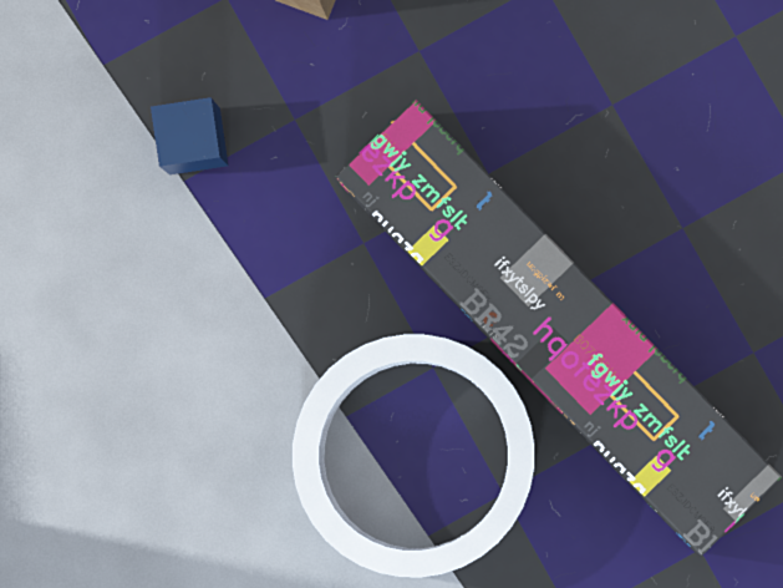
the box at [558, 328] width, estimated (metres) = 0.044
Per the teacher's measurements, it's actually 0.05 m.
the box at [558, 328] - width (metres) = 0.05
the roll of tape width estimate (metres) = 0.108
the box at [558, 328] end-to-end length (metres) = 0.234
